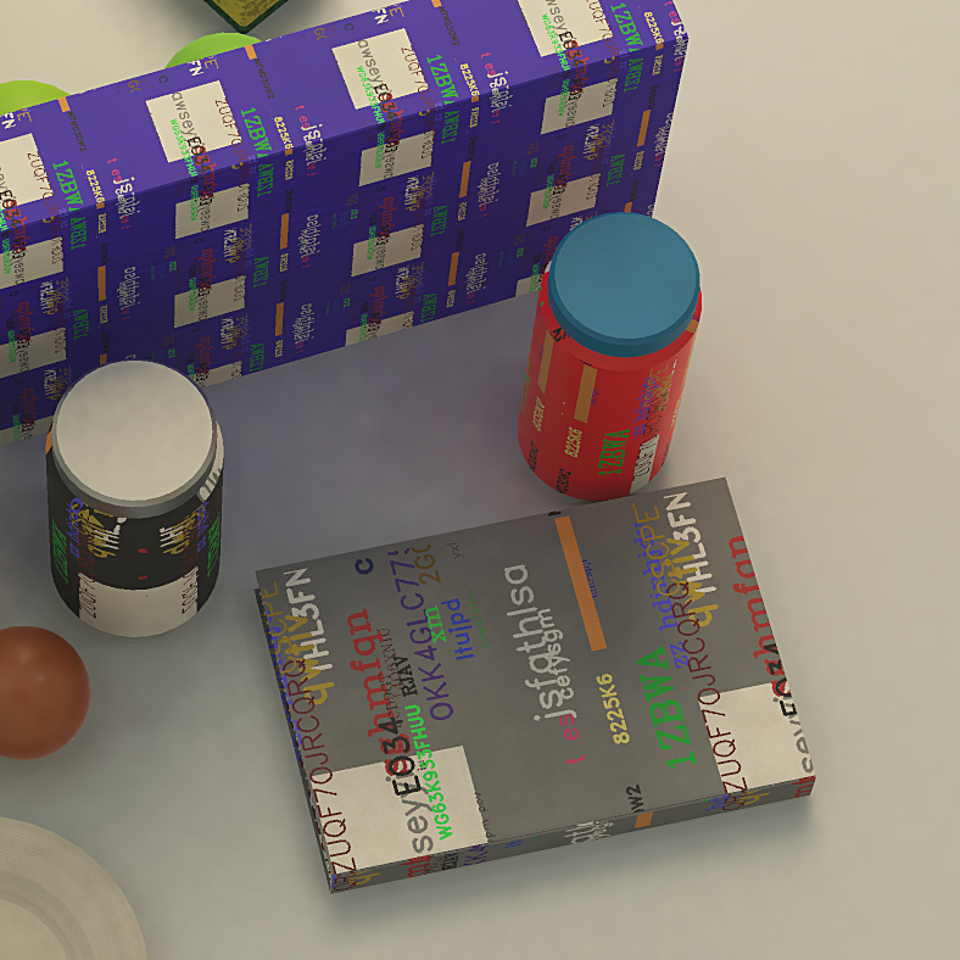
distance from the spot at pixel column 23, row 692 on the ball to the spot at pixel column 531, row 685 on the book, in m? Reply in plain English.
About 0.22 m, straight-line.

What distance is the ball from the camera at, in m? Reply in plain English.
1.91 m from the camera.

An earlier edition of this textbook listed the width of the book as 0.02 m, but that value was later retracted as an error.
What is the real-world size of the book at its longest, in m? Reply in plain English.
Approximately 0.21 m.

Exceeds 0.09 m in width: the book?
Yes

